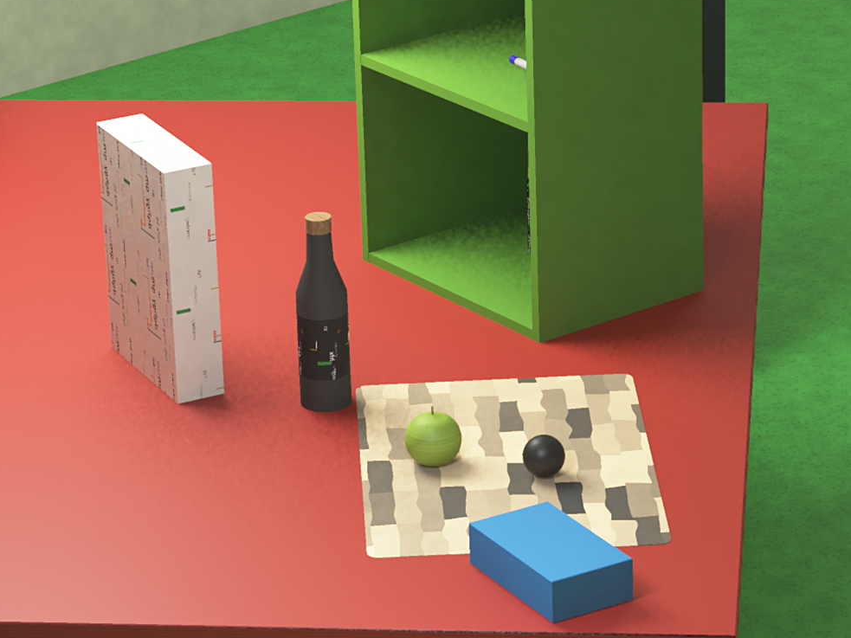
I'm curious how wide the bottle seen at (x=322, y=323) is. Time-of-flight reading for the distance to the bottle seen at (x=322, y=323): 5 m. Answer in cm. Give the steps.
Distance from the camera ≈ 500.0 cm (given)
Edges: (296, 313), (347, 310)
Size in pixels = √((347 − 296)² + (313 − 310)²) = 51 px
Focal length ≈ 3860 px
True size = distance from the camera × size in pixels / focal length = 500.0 × 51 / 3860 = 6.6 cm
